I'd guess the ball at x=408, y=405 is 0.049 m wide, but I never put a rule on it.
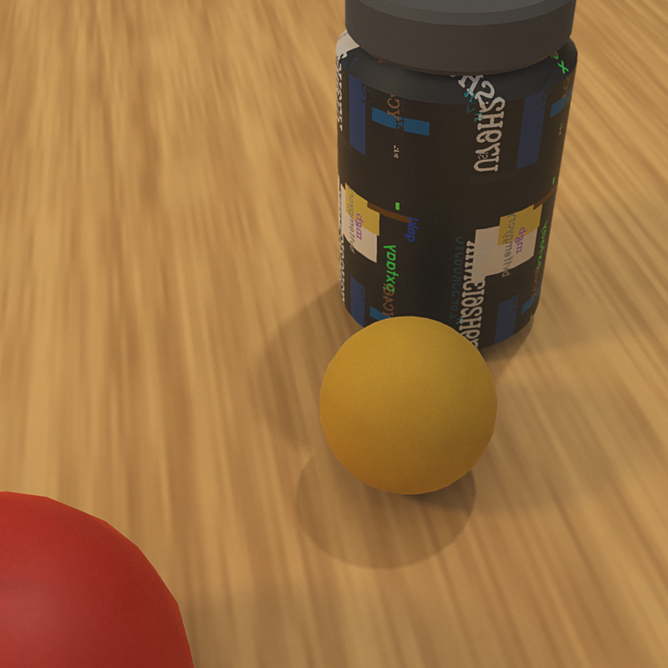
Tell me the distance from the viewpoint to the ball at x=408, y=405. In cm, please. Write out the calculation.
Actual size ≈ 4.2 cm
Edge pixels: (319, 405), (497, 405)
Size in pixels = 497 - 319 = 178 px
Focal length ≈ 950 px
Depth = focal length * actual size / size in pixels = 950 * 4.2 / 178 = 22.4 cm
